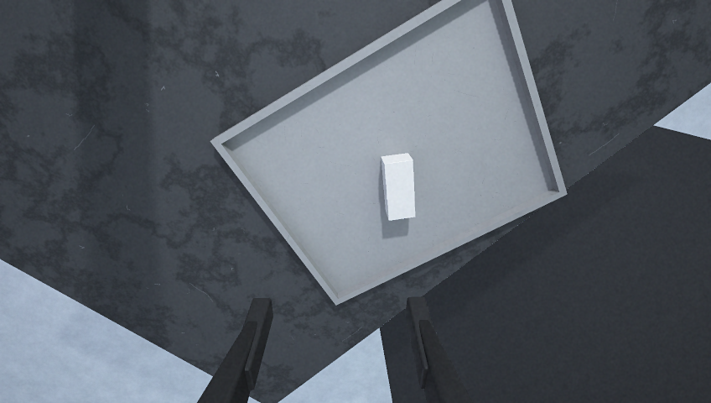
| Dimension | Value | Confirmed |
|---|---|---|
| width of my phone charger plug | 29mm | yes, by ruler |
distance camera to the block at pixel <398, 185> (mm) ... 344
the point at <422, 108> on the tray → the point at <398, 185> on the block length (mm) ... 80
